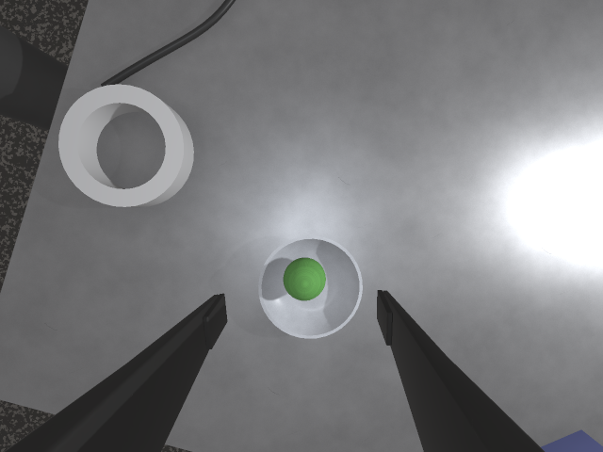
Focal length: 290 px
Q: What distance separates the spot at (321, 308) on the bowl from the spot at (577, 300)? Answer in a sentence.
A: The direct distance between the spot at (321, 308) on the bowl and the spot at (577, 300) works out to 0.276 metres.
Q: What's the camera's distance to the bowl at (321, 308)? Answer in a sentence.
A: The depth of the bowl at (321, 308) is 0.297 metres.
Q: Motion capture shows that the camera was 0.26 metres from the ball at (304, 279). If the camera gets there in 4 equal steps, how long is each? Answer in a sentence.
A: Going by the figure you gave, it's 0.065 metres.
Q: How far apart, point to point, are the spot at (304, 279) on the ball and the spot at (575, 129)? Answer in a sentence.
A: Measured point to point, the spot at (304, 279) on the ball and the spot at (575, 129) are 0.326 metres apart.
